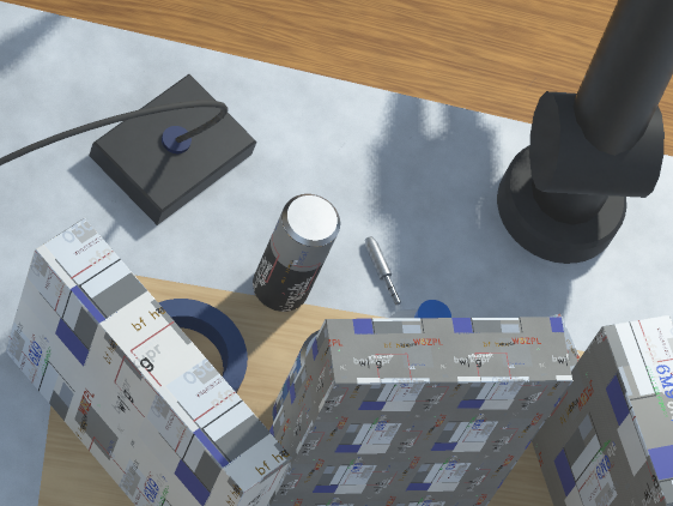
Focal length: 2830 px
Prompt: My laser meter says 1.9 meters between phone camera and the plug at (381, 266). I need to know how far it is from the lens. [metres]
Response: 1.9

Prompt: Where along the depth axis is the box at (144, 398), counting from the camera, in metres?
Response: 1.7

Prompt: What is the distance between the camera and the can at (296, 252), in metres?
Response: 1.8

